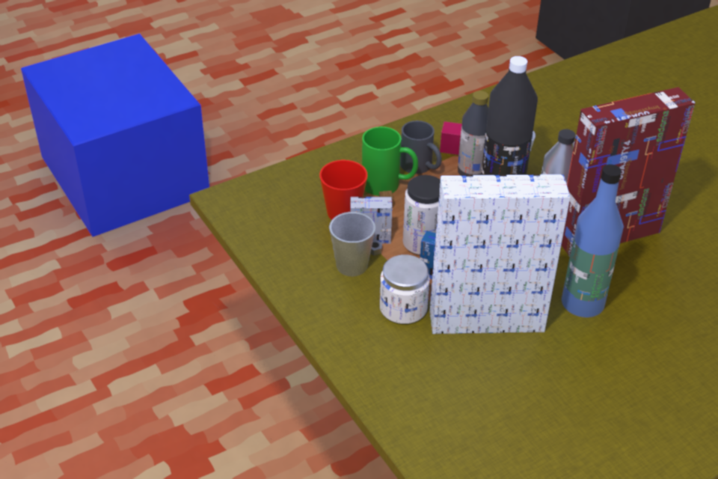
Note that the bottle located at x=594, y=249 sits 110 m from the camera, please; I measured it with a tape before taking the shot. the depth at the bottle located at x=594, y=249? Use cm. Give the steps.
110 m can't be right, so I'll go by the picture.
Physical size: about 7.3 cm
Edges: (574, 235), (618, 245)
Size in pixels = sqrt((618 - 574)^2 + (245 - 235)^2) = 45 px
Focal length: about 1070 px
Depth = focal length * physical size / size in pixels = 1070 * 7.3 / 45 = 173.6 cm
